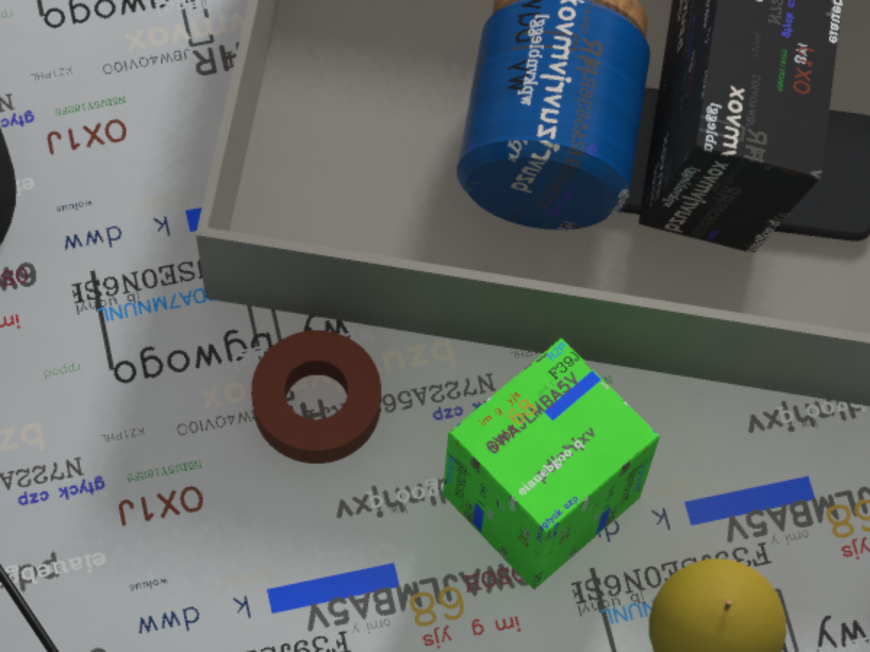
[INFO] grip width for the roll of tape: 2.5 inches
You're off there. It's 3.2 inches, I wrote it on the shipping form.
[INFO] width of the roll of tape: 3.2 inches
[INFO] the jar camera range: 57.3 inches
